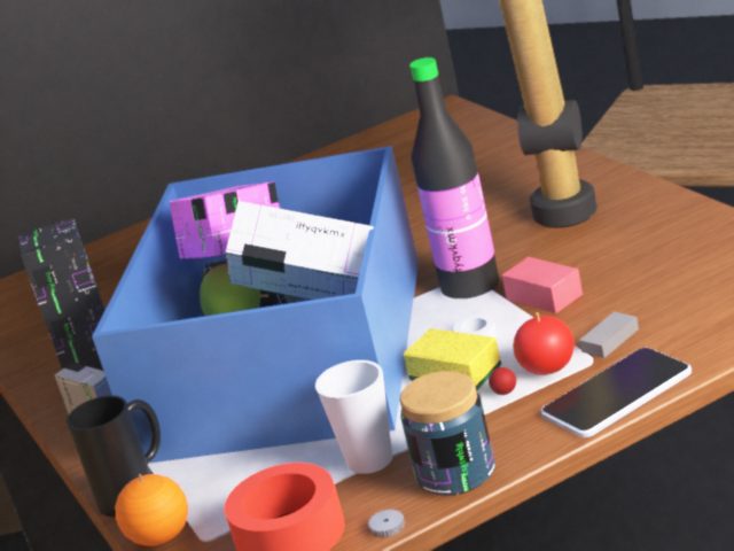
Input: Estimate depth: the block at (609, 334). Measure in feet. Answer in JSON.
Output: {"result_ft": 5.6}
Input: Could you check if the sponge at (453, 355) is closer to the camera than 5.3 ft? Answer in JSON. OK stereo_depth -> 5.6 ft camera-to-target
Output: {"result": false}
